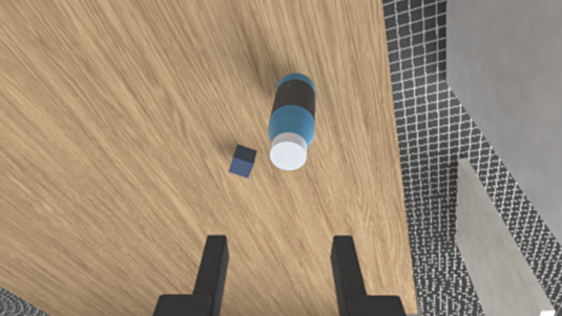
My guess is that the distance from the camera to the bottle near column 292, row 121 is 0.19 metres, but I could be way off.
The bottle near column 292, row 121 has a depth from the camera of 0.26 metres.
